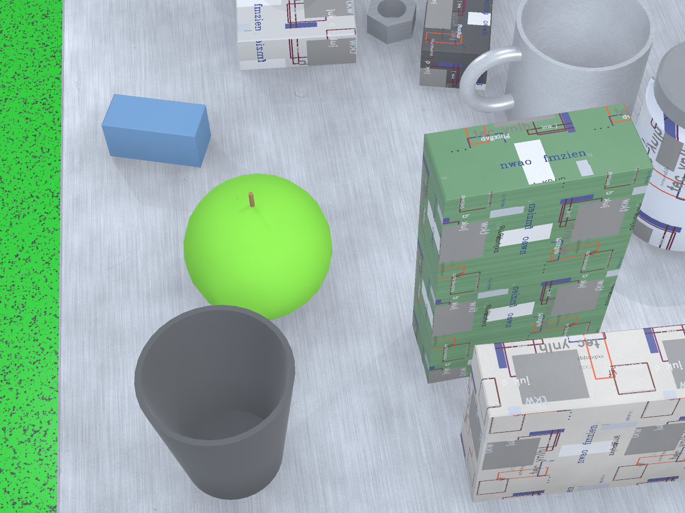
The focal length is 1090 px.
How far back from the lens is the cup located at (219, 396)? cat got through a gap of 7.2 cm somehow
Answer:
58.8 cm
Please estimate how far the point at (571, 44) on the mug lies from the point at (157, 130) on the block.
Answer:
28.4 cm
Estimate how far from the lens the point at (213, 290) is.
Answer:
59.5 cm
